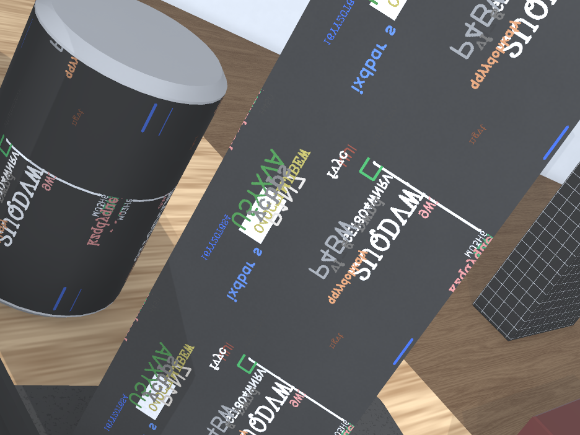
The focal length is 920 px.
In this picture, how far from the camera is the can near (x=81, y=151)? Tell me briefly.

Looks like 317 mm.

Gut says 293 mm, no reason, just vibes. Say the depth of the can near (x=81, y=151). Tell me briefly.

Roughly 317 mm from the viewpoint.

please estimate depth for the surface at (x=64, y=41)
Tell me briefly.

Estimated at 306 mm.

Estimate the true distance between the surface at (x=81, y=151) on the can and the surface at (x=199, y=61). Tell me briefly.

57 mm or so.

